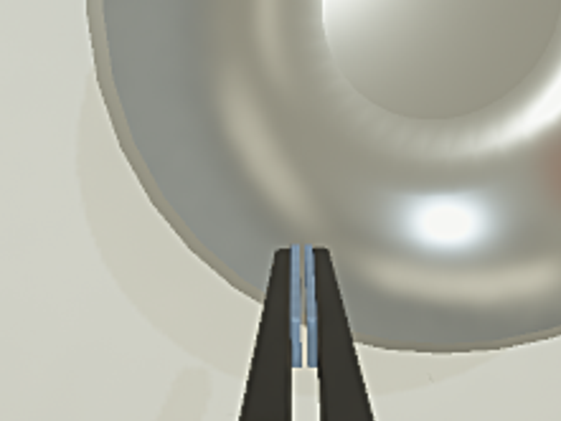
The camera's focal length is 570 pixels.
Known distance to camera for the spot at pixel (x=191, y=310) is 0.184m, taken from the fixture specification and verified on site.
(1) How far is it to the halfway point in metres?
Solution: 0.092m
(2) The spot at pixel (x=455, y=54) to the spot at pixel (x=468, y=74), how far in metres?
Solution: 0.007m
